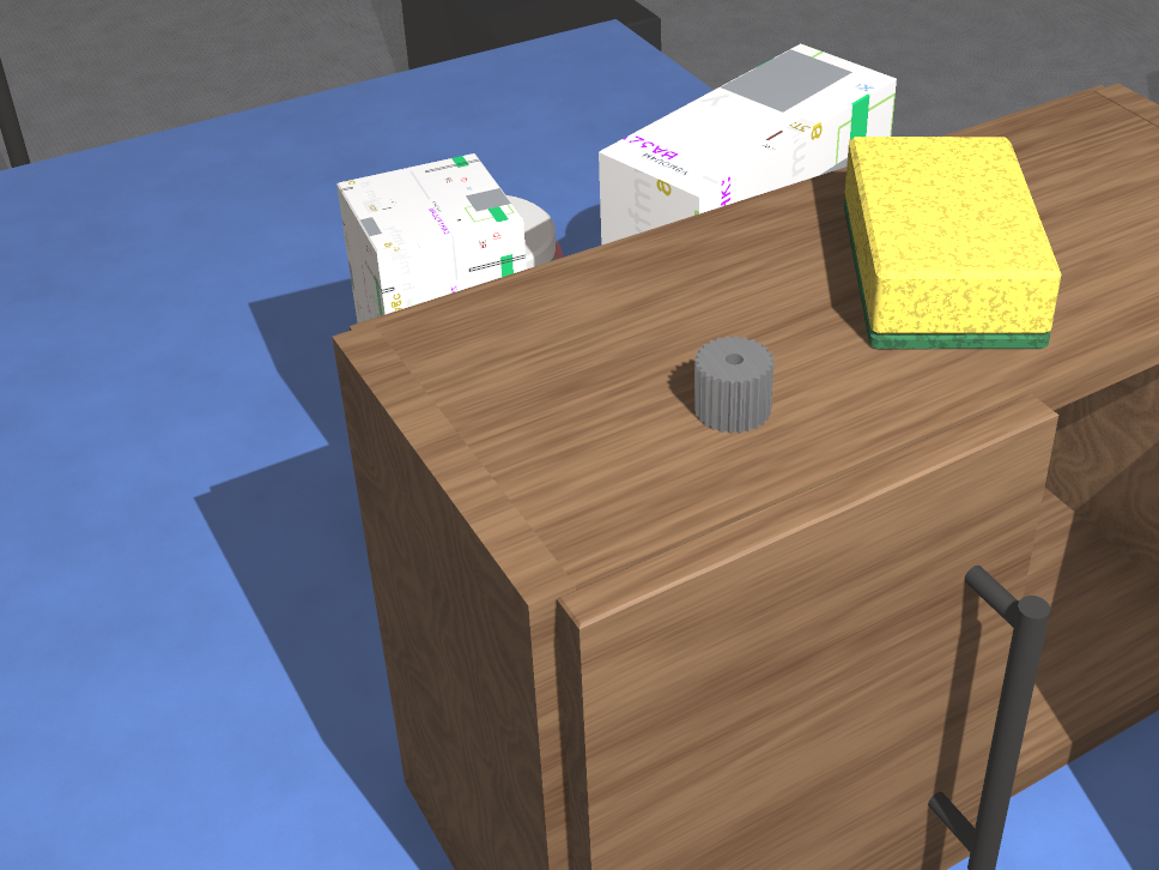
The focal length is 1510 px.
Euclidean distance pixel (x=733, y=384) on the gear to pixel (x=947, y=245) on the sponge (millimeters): 103
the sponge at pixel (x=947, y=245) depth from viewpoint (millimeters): 539
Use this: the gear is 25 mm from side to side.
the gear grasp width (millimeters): 25
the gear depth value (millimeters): 485
